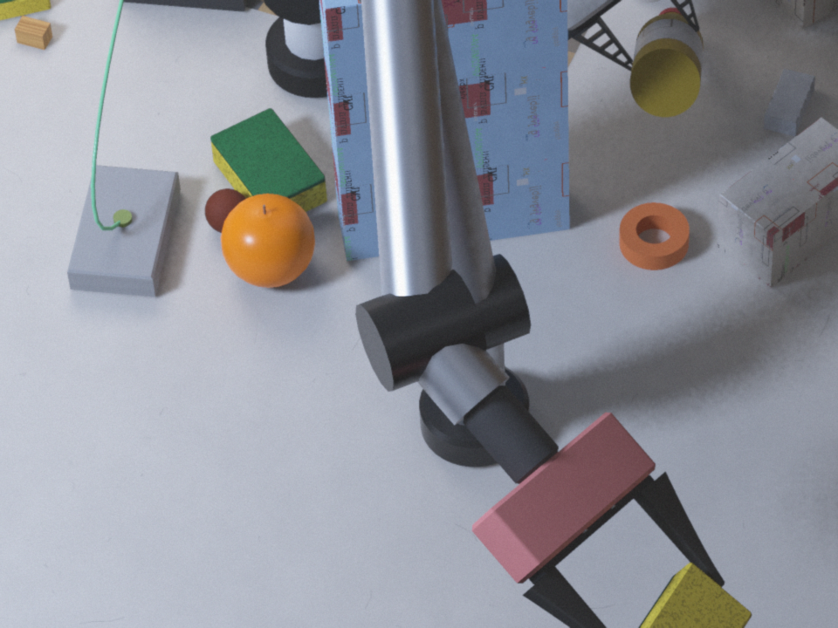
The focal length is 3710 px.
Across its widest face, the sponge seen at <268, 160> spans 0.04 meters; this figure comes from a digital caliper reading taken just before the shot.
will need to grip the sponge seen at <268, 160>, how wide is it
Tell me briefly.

The true width of the sponge seen at <268, 160> is 0.04 meters.

